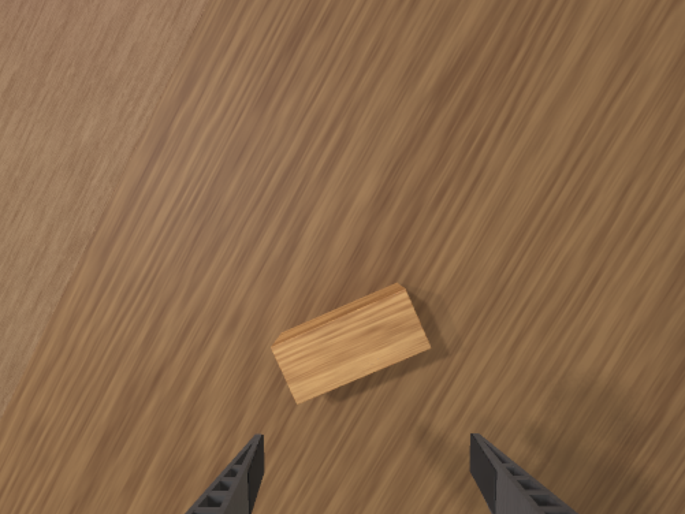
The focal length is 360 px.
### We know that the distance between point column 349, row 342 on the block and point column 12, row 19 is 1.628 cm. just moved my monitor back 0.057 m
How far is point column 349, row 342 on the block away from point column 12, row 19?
About 1.628 m, going by the photo. Is 1.628 cm a typo?

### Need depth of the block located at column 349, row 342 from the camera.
0.262 m.

